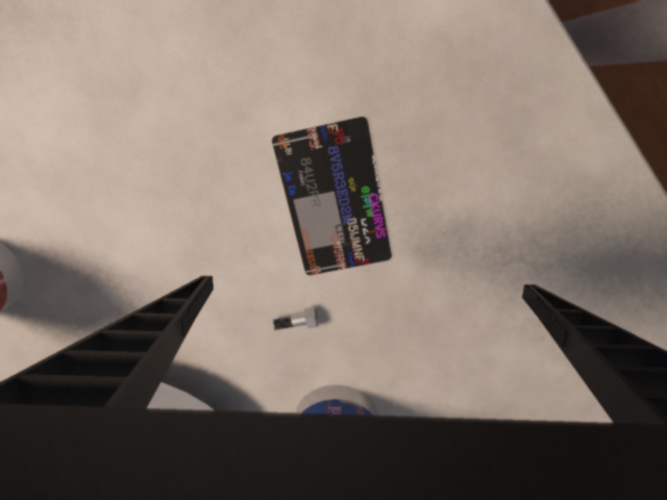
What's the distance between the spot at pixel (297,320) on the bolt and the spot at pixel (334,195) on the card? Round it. 8 cm
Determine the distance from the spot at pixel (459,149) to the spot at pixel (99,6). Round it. 20 cm
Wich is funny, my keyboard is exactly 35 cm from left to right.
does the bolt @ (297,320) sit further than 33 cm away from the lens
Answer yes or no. No
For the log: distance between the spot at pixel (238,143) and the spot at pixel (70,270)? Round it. 13 cm
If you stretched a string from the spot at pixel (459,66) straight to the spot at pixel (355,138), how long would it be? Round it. 6 cm
